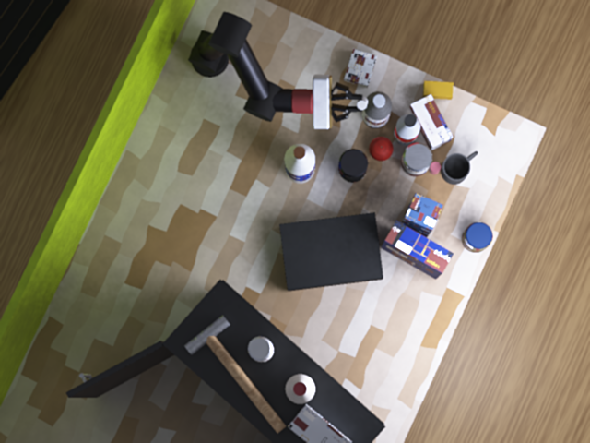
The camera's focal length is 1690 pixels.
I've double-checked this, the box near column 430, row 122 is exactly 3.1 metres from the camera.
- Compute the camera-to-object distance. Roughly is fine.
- It's 3.1 metres.
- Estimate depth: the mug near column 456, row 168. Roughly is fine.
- Depth: 3.1 metres.
